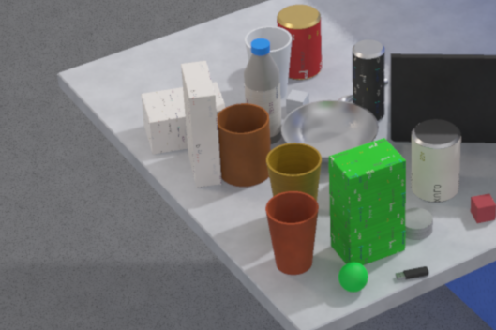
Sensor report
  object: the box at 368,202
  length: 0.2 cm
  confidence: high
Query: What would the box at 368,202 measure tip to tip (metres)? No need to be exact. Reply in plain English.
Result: 0.2 cm can't be right. It looks like about 0.2 metres.
